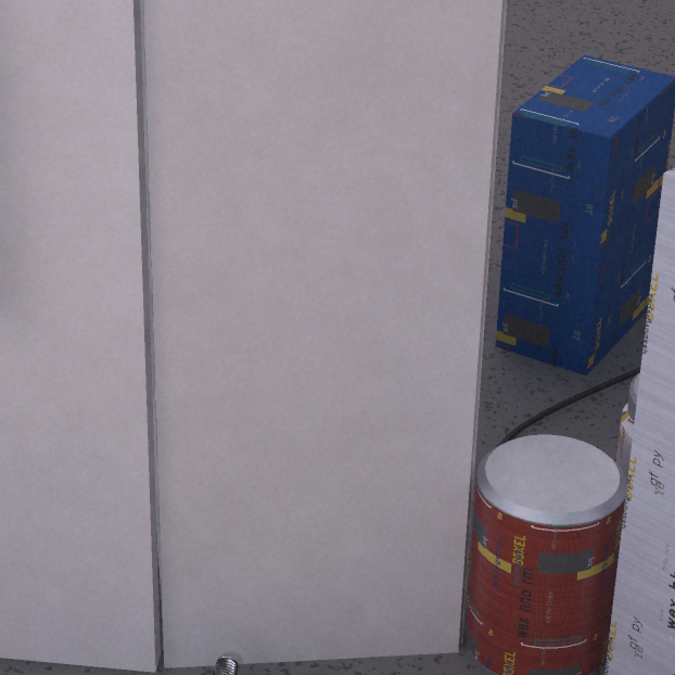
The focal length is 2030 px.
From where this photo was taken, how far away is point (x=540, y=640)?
approximately 101.4 centimetres

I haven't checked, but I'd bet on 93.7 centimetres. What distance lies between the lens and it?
approximately 101.4 centimetres

